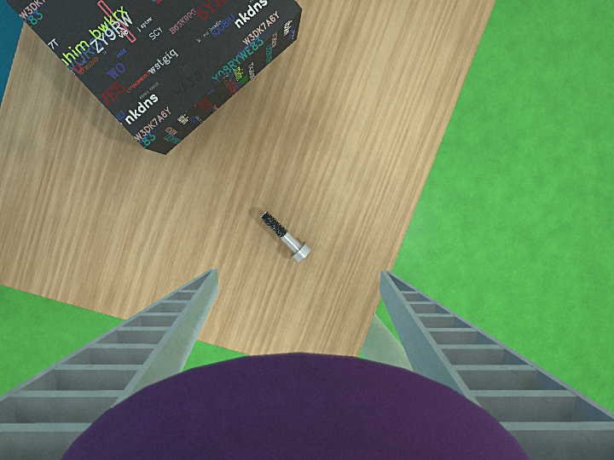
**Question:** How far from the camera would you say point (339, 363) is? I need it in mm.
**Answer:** Its depth is about 40 mm.

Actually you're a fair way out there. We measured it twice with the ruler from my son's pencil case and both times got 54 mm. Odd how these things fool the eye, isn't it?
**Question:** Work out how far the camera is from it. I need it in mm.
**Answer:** That's 54 mm.

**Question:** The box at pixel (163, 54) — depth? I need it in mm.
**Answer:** That's 489 mm.

